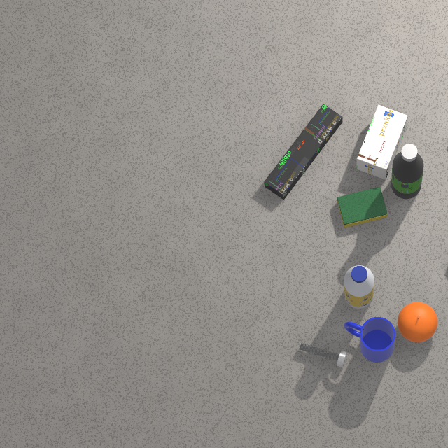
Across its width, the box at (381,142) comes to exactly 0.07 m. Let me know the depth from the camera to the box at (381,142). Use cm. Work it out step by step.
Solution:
Real size = 7.0 cm (from the question)
Edges: (365, 135), (397, 148)
Size in pixels = √((397 − 365)² + (148 − 135)²) = 35 px
Focal length ≈ 2090 px
Distance = focal length × real size ÷ size in pixels = 2090 × 7.0 ÷ 35 = 418.0 cm
